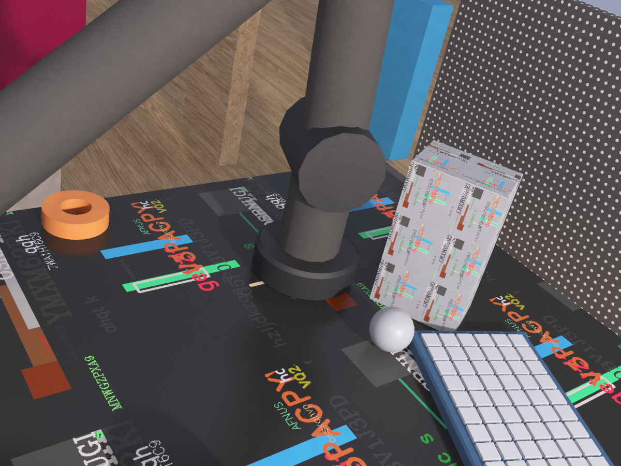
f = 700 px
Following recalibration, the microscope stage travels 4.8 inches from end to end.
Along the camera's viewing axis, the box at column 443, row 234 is 26.3 inches out.
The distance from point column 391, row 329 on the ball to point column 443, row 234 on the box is 4.1 inches.
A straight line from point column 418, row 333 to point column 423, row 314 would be 1.5 inches long.
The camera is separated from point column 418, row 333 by 26.8 inches.
